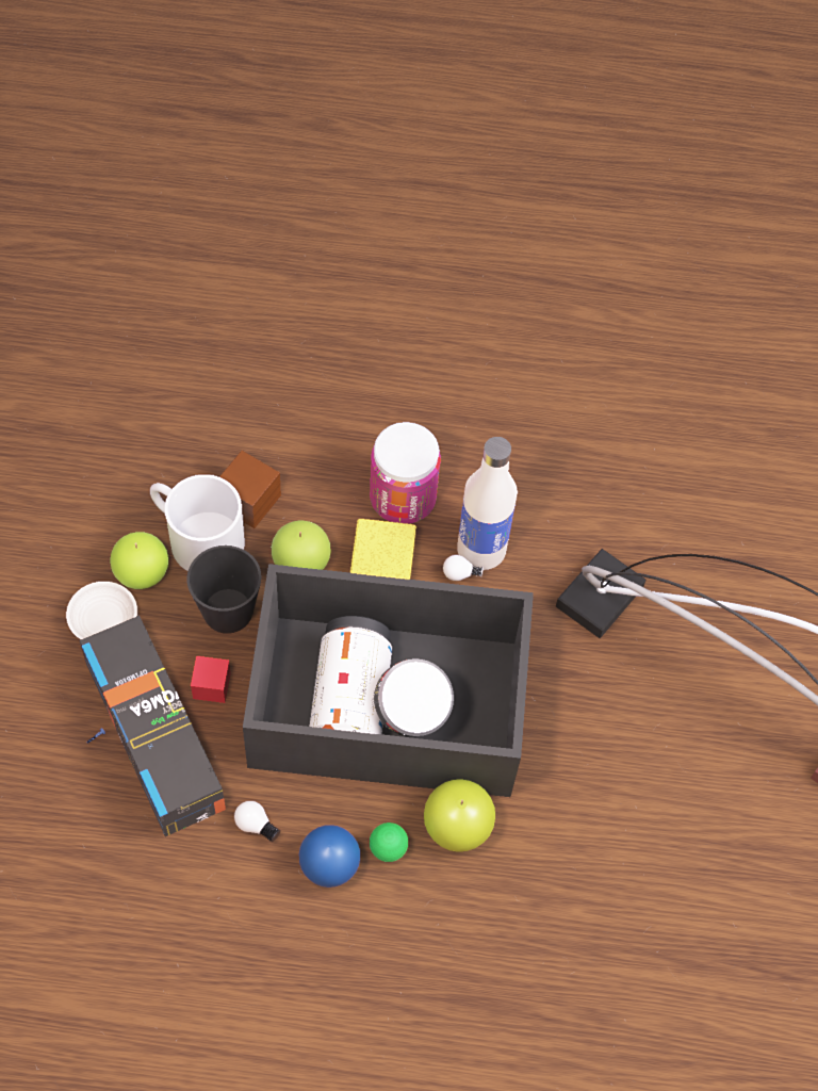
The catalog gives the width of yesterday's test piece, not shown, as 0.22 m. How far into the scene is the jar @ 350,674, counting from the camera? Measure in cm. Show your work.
Actual size ≈ 7.2 cm
Edges: (317, 669), (379, 676)
Size in the image = √((379 - 317)² + (676 - 669)²) = 62 px
Focal length ≈ 1710 px
Distance from the camera = focal length · actual size / size in the image = 1710 · 7.2 / 62 = 198.6 cm
